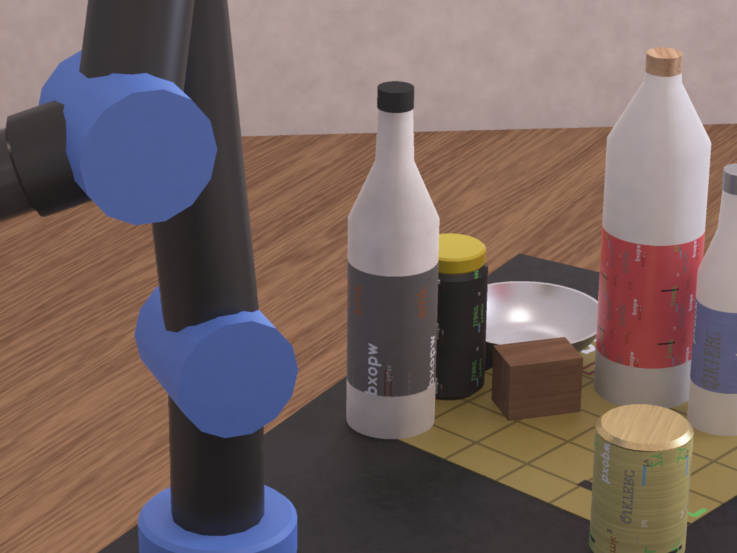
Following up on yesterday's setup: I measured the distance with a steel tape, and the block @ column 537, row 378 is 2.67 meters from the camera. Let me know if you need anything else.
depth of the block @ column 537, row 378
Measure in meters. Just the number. 2.67
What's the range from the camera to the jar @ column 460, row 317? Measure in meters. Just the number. 2.68
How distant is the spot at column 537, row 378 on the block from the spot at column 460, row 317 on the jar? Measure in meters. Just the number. 0.11
